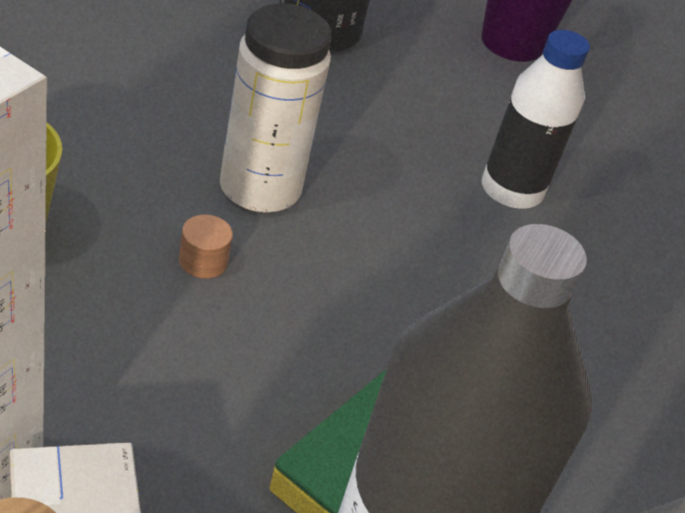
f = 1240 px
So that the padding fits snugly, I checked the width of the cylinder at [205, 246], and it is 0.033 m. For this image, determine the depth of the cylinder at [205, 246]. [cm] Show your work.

Real size ≈ 3.3 cm (as stated)
Endpoints: (181, 243), (229, 249)
Apparent size = √((229 - 181)² + (249 - 243)²) = 48 px
Depth = focal length × real size / apparent size = 1240 × 3.3 / 48 = 85.2 cm
